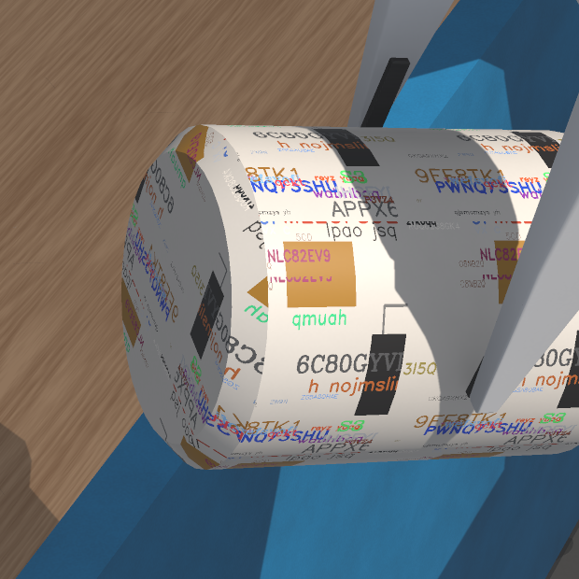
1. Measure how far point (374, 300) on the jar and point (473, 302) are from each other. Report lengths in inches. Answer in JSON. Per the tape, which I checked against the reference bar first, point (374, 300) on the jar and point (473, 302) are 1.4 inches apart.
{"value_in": 1.4}
